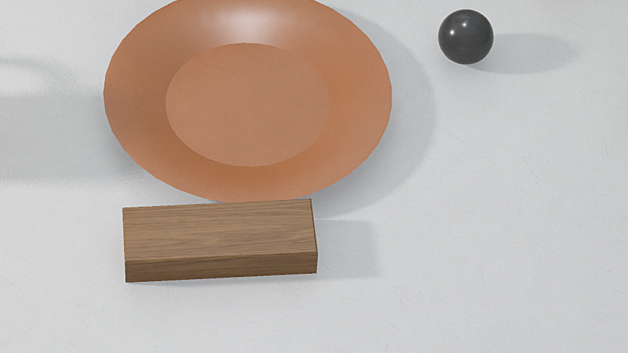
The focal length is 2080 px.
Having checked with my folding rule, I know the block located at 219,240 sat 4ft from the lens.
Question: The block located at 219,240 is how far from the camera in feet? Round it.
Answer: Depth: 4ft.

